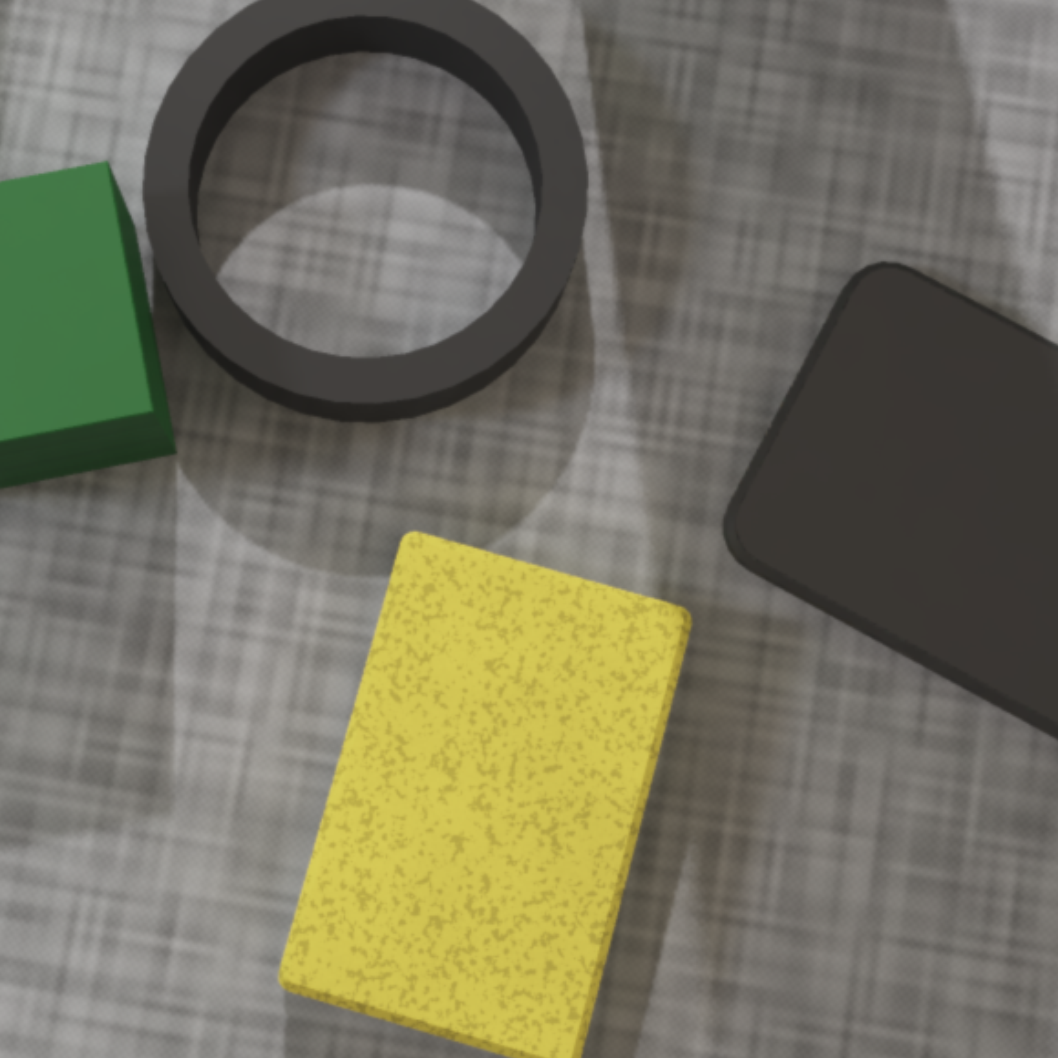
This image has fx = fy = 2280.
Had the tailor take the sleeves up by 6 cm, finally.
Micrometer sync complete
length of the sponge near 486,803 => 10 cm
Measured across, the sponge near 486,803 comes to 6 cm.
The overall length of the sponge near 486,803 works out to 10 cm.
